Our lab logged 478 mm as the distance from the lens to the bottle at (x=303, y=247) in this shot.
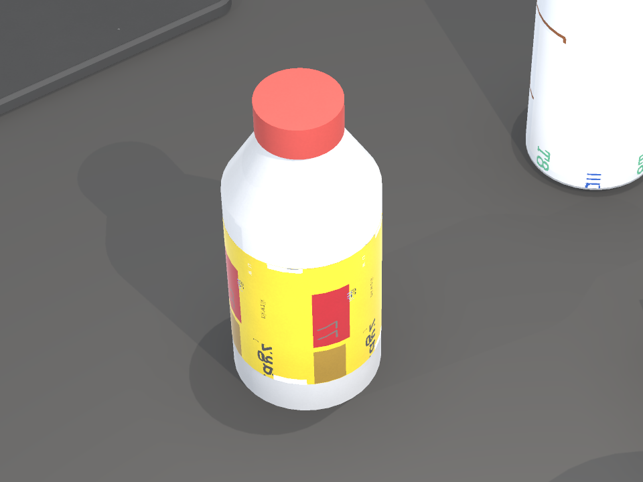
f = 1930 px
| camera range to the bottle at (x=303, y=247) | 478 mm. |
